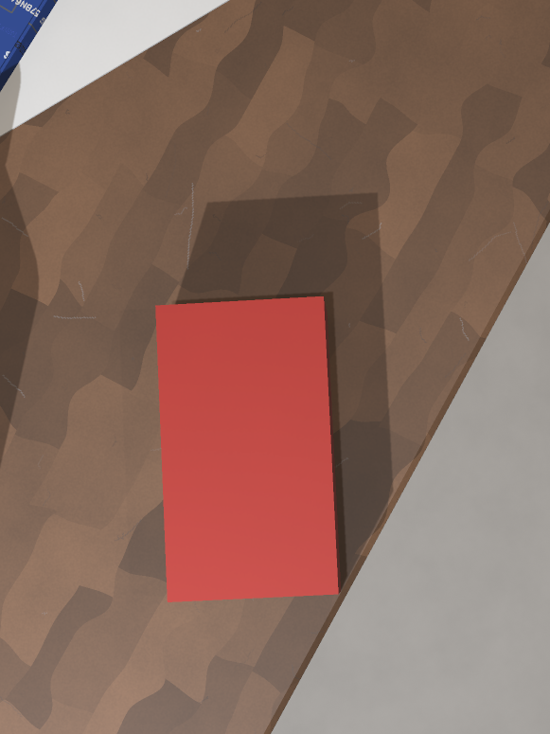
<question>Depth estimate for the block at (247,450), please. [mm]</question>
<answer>roughly 484mm</answer>
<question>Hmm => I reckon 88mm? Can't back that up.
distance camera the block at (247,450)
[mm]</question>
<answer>roughly 484mm</answer>
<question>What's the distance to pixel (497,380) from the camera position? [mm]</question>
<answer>roughly 1436mm</answer>
